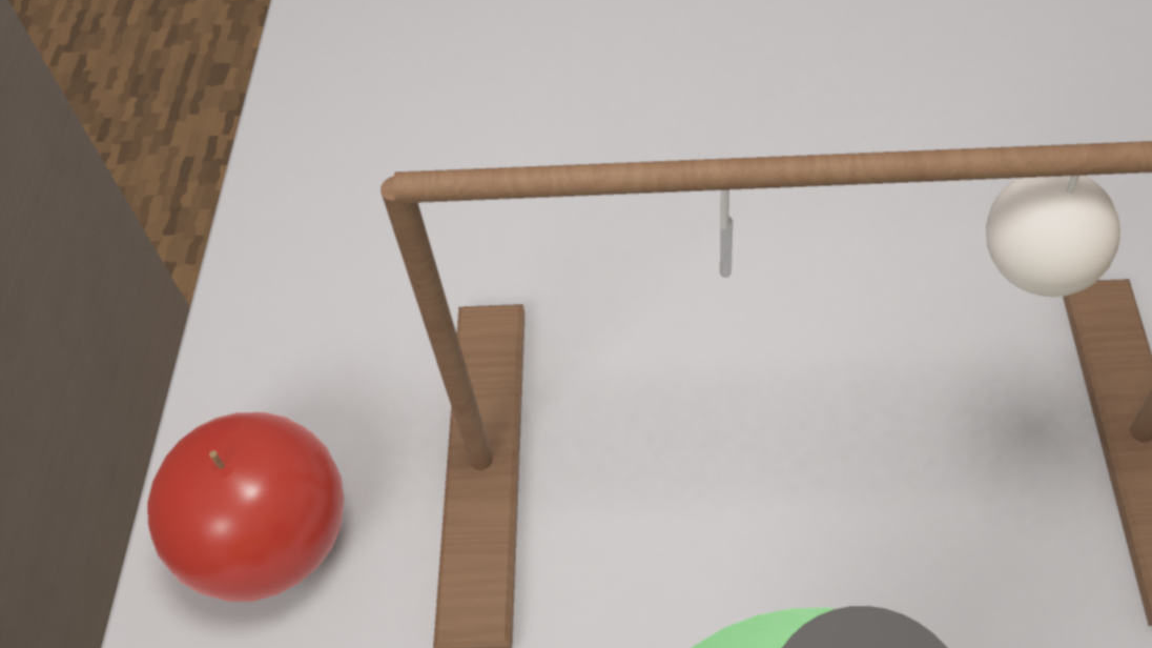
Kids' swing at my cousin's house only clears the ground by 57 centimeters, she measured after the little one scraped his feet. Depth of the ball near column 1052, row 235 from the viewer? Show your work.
True size ≈ 4.1 cm
Opposite edges: (986, 236), (1119, 236)
Apparent size = 1119 − 986 = 133 px
Focal length ≈ 1270 px
Distance = focal length × true size ÷ apparent size = 1270 × 4.1 ÷ 133 = 39.2 cm
